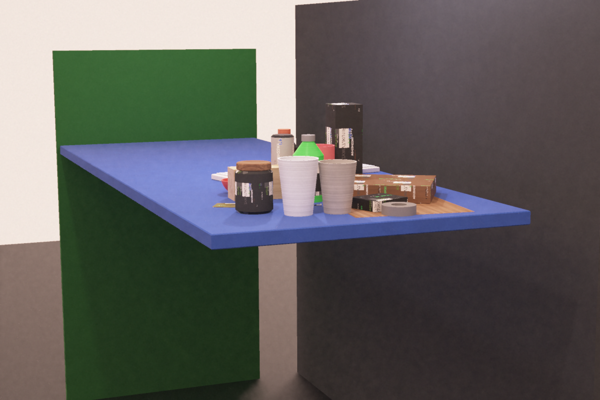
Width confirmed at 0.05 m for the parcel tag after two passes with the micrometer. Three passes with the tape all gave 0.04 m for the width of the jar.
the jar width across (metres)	0.04
